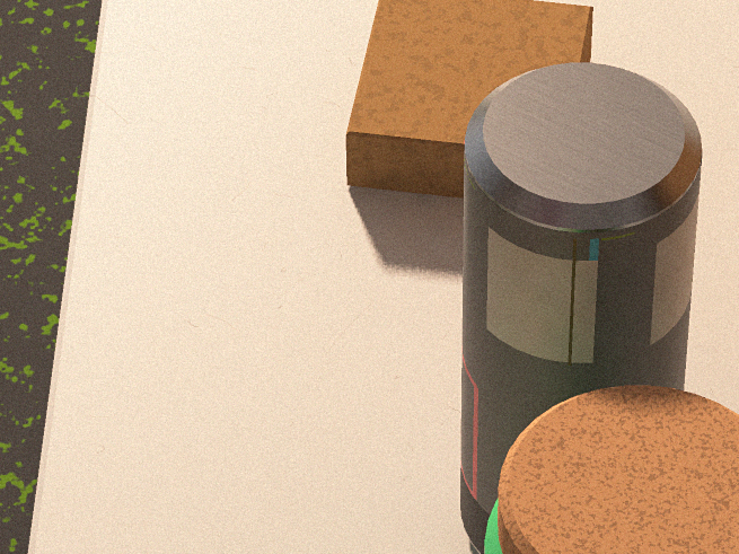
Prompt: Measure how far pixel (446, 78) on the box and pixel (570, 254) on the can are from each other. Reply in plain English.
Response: The distance is about 7.6 inches.

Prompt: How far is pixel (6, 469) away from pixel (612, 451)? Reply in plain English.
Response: About 44.1 inches, straight-line.

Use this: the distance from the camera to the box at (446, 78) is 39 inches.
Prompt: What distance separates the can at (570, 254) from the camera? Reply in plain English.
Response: The depth is 31.7 inches.

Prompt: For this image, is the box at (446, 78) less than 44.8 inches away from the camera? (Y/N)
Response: Y

